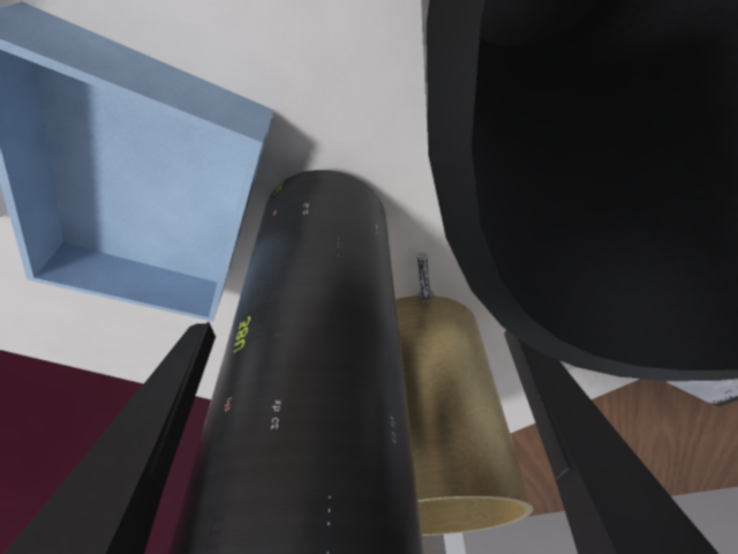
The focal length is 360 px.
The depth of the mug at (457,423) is 15.3cm.
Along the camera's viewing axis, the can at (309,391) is 7.7cm out.
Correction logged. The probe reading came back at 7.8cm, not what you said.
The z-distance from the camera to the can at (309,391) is 7.8cm.
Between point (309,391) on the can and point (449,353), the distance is 11.5cm.
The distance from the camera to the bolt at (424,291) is 19.3cm.
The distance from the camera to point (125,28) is 11.1cm.
